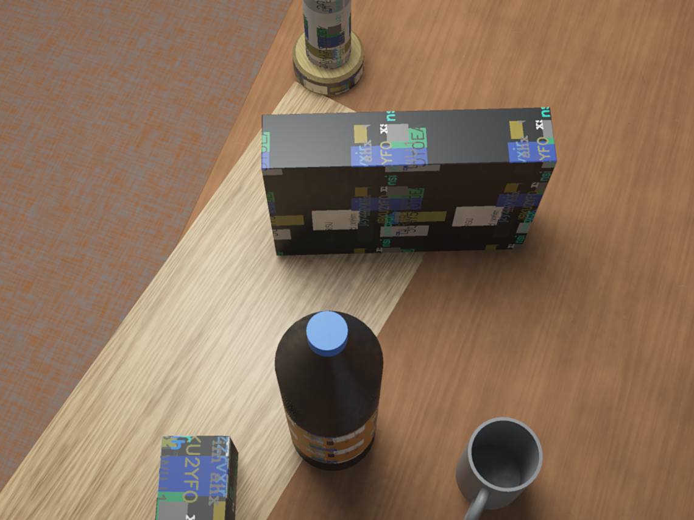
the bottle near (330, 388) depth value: 73.5 cm
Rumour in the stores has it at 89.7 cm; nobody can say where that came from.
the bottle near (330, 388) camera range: 73.5 cm
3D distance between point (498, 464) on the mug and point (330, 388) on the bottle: 30.6 cm
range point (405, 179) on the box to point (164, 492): 36.7 cm
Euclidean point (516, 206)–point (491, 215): 3 cm
